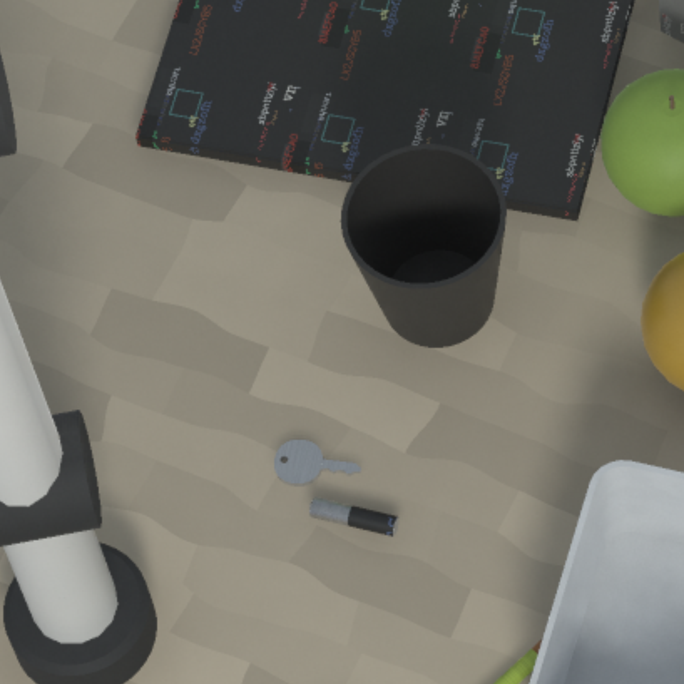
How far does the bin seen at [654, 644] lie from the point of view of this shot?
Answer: 2.05 m
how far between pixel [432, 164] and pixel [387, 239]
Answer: 0.05 m
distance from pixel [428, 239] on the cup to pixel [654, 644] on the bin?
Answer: 0.25 m
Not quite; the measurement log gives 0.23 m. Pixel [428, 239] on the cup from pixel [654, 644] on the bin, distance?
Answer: 0.23 m
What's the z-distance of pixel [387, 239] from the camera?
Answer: 1.95 m
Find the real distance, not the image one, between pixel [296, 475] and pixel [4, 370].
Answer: 0.31 m
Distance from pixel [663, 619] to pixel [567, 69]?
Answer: 0.29 m
